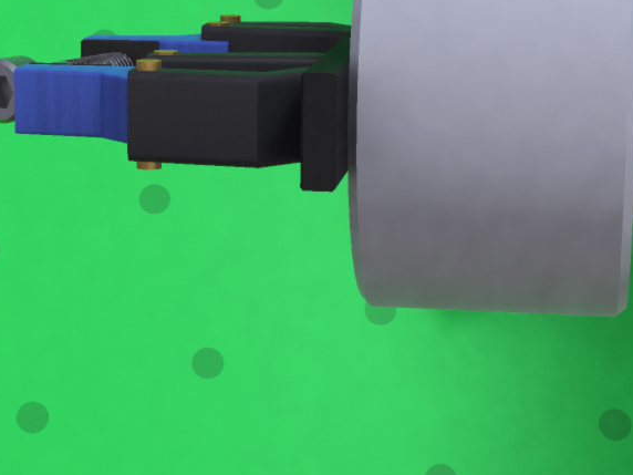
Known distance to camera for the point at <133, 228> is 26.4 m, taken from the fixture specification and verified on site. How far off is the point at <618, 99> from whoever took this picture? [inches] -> About 13.9 inches
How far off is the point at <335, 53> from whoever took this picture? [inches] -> About 14.6 inches
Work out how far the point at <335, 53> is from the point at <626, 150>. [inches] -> About 2.2 inches
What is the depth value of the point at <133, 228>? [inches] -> I think there's been a mix-up: it looks like 26.4 inches, not 26.4 m.
